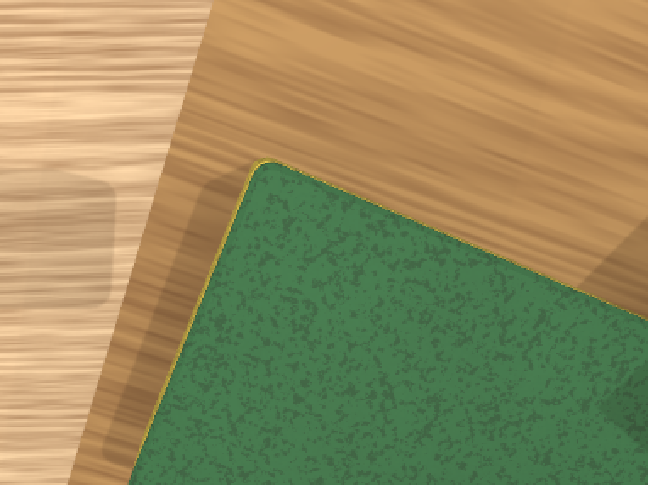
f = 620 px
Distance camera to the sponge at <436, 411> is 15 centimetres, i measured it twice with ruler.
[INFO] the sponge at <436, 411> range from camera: 15 centimetres
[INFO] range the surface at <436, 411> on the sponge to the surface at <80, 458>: 10.7 centimetres
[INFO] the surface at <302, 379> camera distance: 14.4 centimetres
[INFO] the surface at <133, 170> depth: 16.5 centimetres
